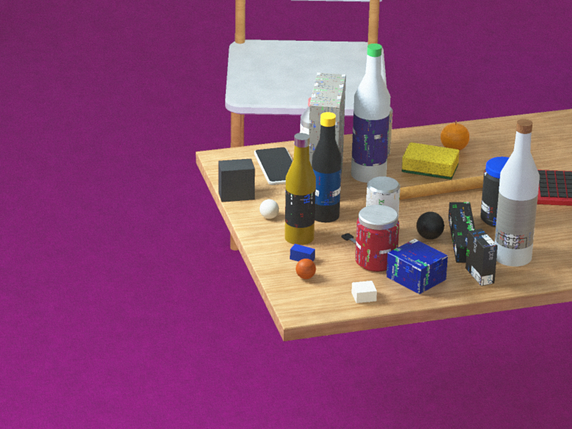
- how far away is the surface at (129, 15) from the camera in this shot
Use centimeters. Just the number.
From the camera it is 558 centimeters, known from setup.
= 558
